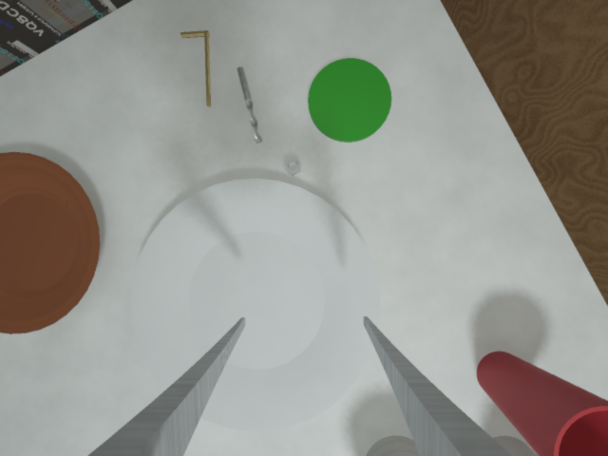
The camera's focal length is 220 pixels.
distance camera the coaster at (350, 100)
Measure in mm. 230mm.
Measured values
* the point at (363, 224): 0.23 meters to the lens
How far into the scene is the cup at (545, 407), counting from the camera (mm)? 157mm.
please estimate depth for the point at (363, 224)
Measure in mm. 230mm.
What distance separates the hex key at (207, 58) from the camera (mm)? 233mm.
